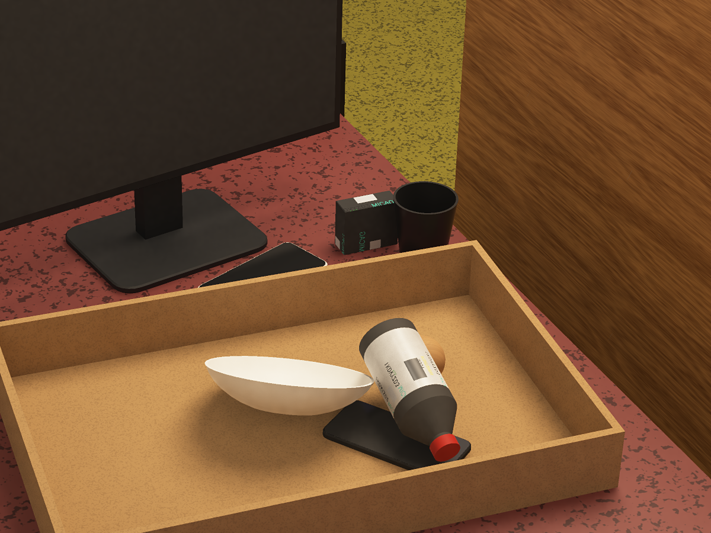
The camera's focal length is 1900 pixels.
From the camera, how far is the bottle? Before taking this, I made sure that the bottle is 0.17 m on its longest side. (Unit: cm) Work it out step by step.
Physical size ≈ 17.0 cm (your figure)
Opposite edges: (379, 323), (450, 458)
Apparent size = √((450 - 379)² + (458 - 323)²) = 153 px
Depth = focal length · physical size / apparent size = 1900 · 17.0 / 153 = 211.1 cm
